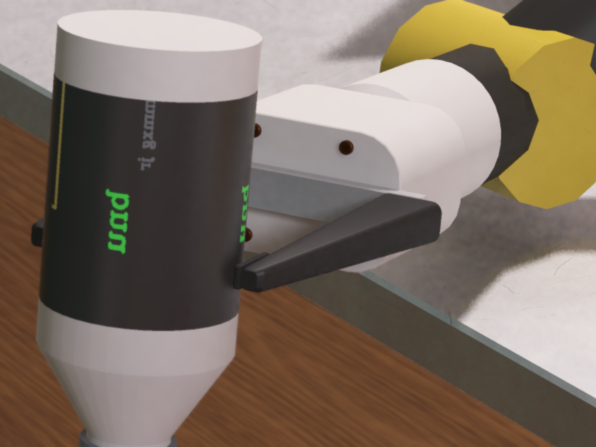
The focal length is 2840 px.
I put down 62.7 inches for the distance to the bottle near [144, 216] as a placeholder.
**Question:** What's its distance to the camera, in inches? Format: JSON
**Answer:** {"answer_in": 32.3}

